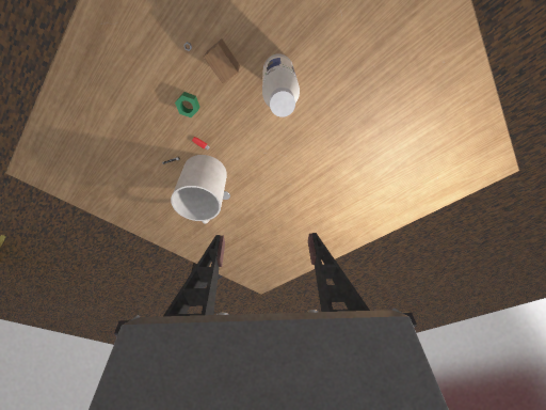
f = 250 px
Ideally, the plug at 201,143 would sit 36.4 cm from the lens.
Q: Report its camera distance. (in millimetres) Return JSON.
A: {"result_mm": 457}
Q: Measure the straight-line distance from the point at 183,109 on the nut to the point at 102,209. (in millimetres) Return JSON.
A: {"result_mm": 344}
